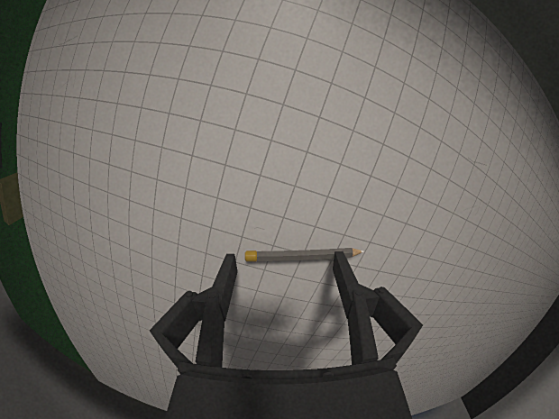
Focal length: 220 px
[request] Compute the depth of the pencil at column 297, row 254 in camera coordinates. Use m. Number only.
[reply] 0.165
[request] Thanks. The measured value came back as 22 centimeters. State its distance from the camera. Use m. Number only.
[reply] 0.22
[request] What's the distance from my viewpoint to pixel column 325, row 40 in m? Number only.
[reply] 0.153
